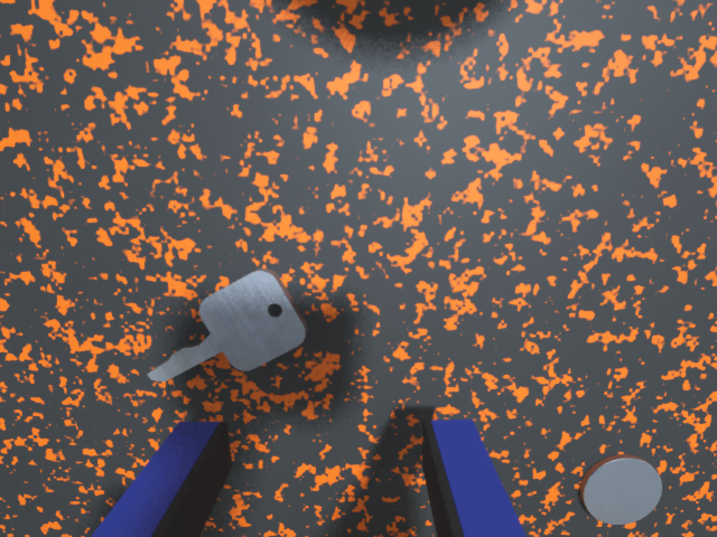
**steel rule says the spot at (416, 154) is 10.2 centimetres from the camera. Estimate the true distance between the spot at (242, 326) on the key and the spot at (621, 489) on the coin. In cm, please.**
Roughly 13.3 centimetres.

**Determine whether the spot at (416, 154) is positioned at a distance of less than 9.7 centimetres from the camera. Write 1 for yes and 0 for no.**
0

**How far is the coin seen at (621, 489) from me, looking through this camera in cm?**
Roughly 12 centimetres.

